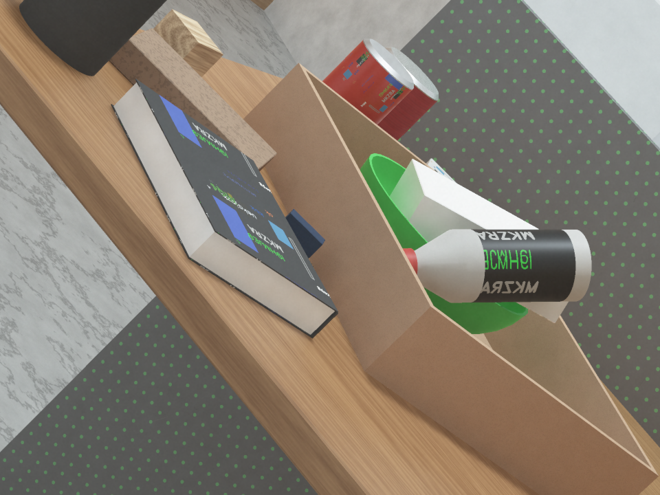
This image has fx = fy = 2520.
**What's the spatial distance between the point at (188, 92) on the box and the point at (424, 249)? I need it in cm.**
24 centimeters

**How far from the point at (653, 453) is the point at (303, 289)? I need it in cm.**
77 centimeters

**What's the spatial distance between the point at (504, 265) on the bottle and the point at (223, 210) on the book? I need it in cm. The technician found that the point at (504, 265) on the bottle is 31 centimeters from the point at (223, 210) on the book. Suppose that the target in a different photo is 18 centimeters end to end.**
31 centimeters

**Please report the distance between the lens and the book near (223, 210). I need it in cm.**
202 centimeters

